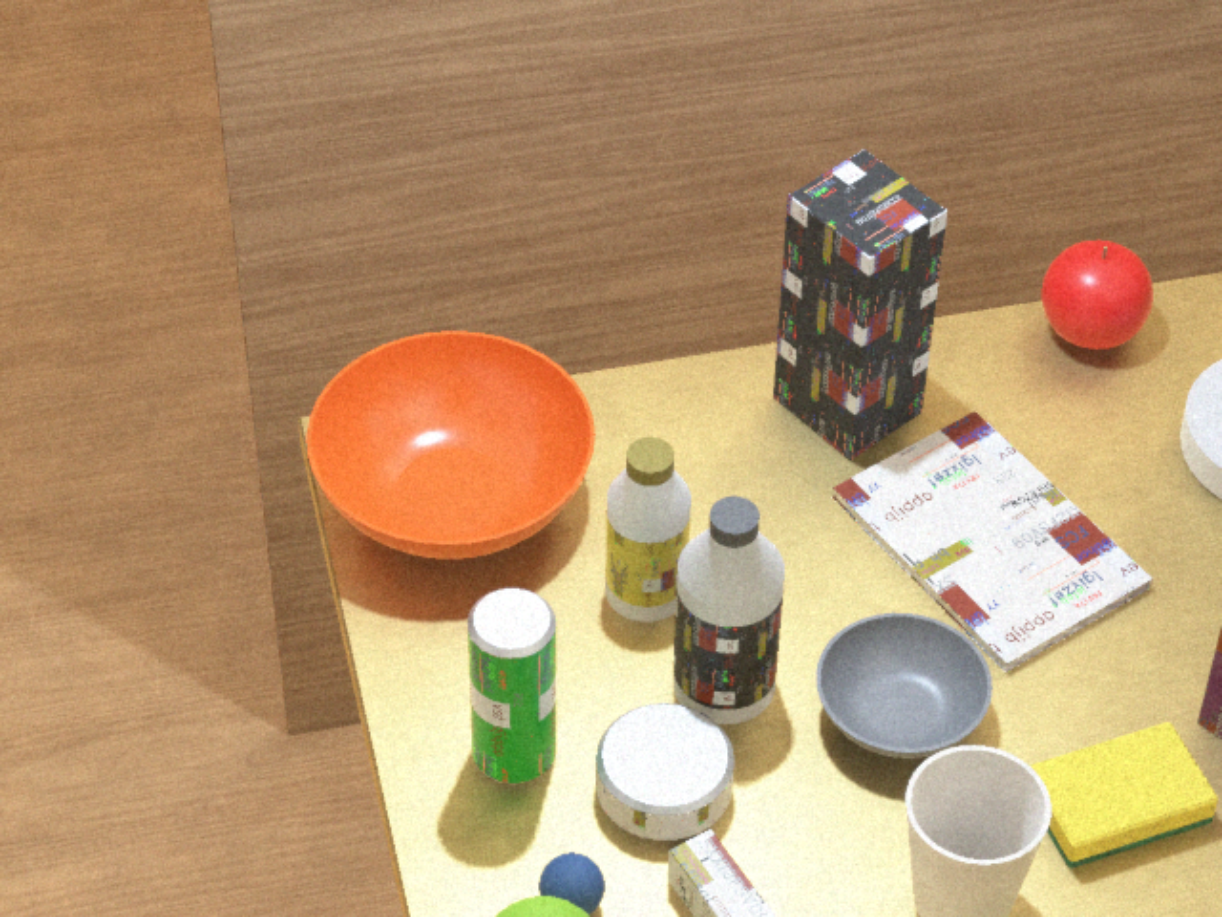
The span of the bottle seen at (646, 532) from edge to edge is 5 centimeters.
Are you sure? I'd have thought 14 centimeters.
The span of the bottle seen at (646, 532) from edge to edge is 5 centimeters.
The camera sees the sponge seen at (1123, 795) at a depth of 190 centimeters.
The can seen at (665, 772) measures 8 centimeters across.
